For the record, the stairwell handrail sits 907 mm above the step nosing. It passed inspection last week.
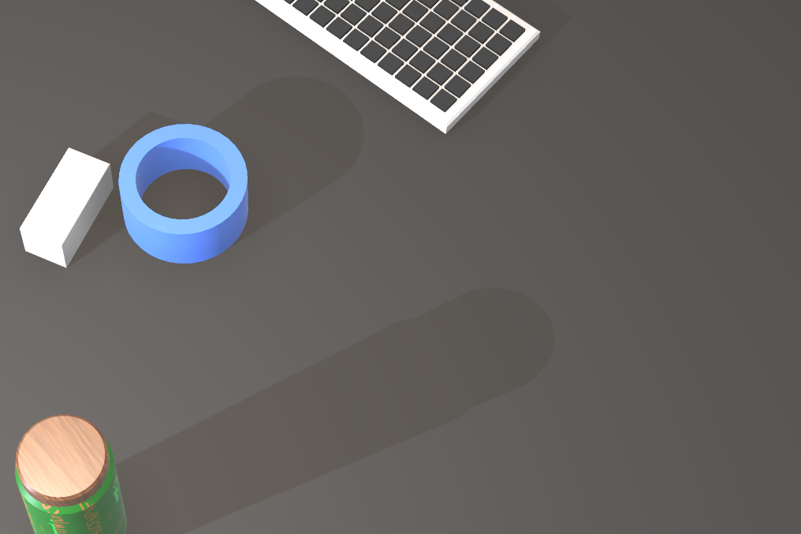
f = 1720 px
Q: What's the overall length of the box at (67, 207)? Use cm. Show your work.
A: Distance ≈ 138.4 cm
Edge pixels: (38, 255), (95, 158)
Span in the image = sqrt((95 - 38)^2 + (255 - 158)^2) = 113 px
True span = distance * span in the image / focal length = 138.4 * 113 / 1720 = 9.1 cm
